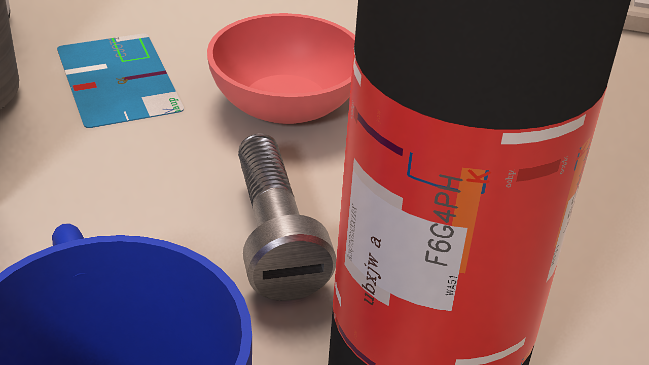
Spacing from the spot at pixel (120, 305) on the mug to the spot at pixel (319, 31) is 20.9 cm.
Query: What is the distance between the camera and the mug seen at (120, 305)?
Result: roughly 27 cm
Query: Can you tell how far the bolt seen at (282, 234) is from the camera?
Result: roughly 31.8 cm
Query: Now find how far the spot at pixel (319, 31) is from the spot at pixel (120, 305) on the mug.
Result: 20.9 cm
